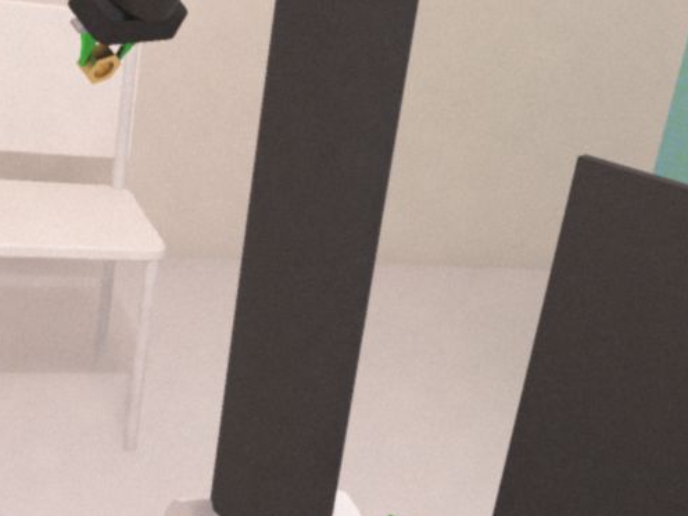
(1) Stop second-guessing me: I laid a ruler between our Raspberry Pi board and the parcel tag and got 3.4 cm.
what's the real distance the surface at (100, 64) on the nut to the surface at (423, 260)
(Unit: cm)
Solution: Around 301.1 cm, point to point.
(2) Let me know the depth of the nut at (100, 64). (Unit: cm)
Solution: I'd estimate 105.5 cm.
